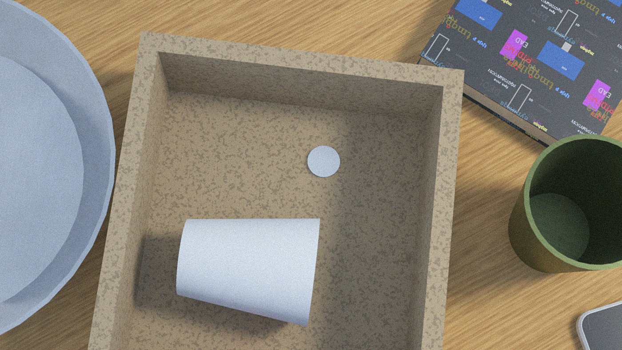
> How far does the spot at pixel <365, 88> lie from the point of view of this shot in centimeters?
~63.2 cm.
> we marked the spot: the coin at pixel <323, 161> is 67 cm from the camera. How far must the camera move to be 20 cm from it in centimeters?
47 cm.
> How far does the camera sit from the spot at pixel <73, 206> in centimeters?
~65.7 cm.
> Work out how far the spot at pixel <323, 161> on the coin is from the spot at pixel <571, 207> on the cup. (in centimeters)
~16.9 cm.
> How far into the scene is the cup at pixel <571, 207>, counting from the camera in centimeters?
~67 cm.
